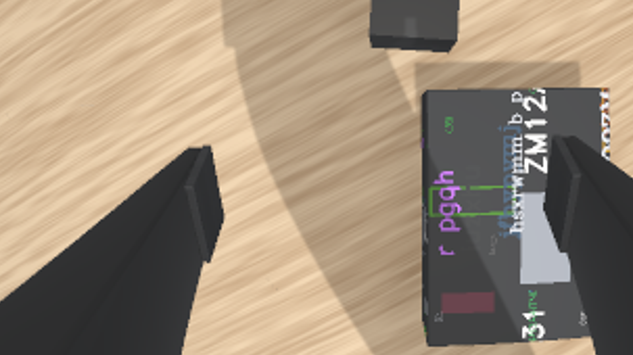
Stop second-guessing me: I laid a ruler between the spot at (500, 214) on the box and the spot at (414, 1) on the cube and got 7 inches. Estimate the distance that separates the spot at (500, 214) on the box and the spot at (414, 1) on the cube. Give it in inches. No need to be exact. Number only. 7
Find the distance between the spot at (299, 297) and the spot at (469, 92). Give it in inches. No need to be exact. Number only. 9
